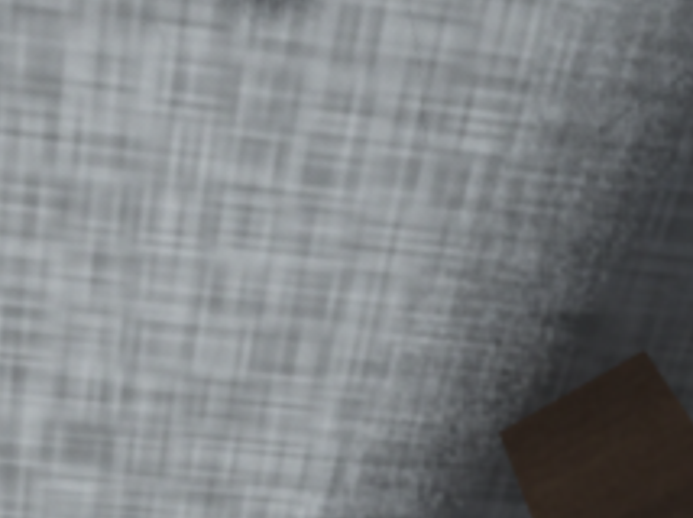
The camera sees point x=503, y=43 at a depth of 203 mm.
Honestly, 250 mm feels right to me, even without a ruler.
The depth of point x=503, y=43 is 203 mm.
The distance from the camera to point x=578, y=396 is 244 mm.
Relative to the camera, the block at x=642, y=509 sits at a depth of 213 mm.
